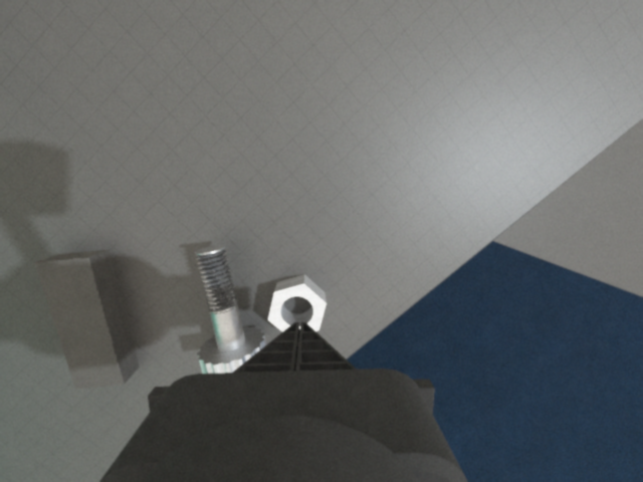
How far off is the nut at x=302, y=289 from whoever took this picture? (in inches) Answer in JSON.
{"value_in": 8.3}

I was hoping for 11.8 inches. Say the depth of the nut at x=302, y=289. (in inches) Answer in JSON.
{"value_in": 8.3}

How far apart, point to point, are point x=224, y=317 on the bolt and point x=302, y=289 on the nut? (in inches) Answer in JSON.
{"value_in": 2.2}

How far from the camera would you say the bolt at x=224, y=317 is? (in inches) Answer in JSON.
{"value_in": 7.9}

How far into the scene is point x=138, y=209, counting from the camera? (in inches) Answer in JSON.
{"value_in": 8.4}

